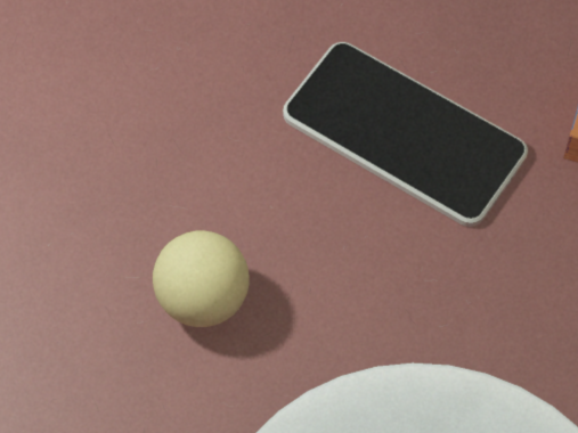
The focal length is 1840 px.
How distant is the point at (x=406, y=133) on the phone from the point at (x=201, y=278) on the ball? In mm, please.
182 mm
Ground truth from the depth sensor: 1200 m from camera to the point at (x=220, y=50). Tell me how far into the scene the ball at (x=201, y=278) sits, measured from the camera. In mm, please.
1053 mm
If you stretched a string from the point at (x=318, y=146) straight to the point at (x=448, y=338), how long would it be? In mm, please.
153 mm
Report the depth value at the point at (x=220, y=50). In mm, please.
I think there's been a mix-up: it looks like 1193 mm, not 1200 m.
